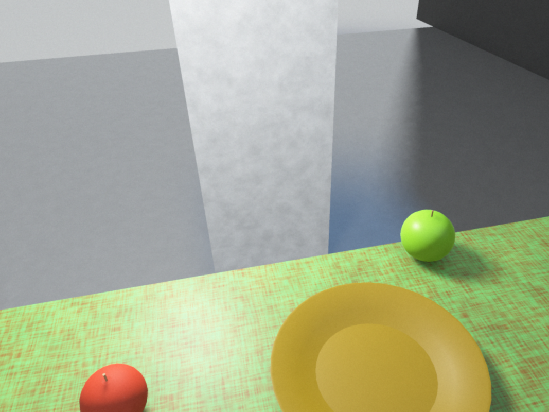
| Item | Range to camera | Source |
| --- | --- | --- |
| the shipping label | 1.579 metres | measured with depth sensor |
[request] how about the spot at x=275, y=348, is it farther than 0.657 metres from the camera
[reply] no
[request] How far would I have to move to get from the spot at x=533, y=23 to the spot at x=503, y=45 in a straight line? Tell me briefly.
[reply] 0.36 metres
